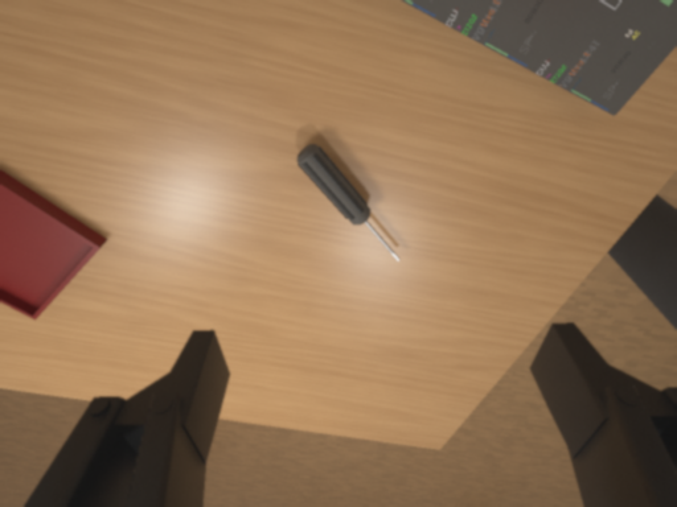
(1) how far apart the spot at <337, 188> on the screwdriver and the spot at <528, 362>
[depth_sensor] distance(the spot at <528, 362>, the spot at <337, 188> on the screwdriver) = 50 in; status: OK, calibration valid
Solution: 50 in.
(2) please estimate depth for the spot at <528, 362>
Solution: 49.4 in.
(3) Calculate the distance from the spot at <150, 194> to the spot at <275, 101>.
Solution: 4.6 in.
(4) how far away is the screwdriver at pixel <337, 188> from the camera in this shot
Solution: 9.4 in.
